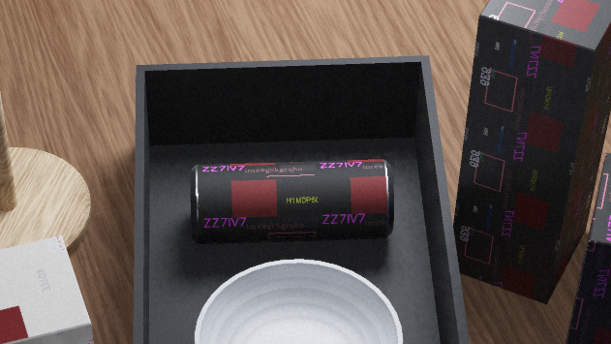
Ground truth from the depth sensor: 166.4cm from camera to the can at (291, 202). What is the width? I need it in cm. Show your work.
Distance from the camera = 166.4 cm (from the question)
Endpoints: (291, 161), (293, 240)
Span in the image = √((293 − 291)² + (240 − 161)²) = 79 px
Focal length ≈ 1800 px
Actual span = distance from the camera × span in the image ÷ focal length = 166.4 × 79 ÷ 1800 = 7.3 cm
